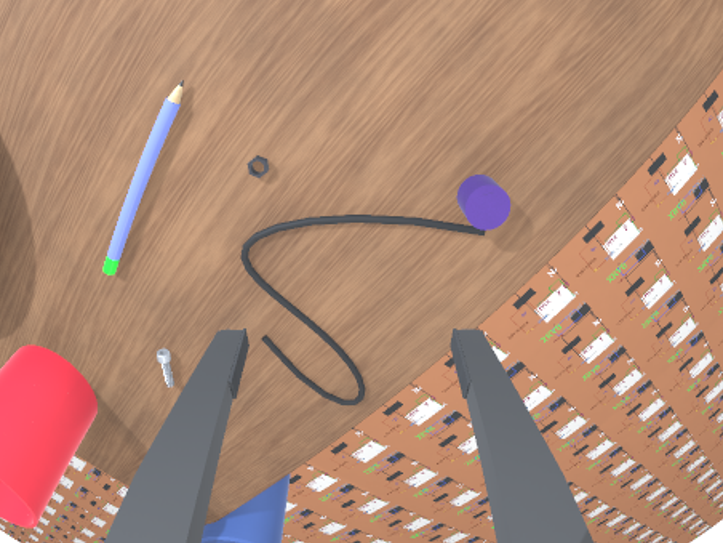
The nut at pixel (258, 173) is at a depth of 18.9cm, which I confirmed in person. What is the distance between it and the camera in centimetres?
18.9cm

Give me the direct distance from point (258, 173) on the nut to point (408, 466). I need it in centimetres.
156.1cm

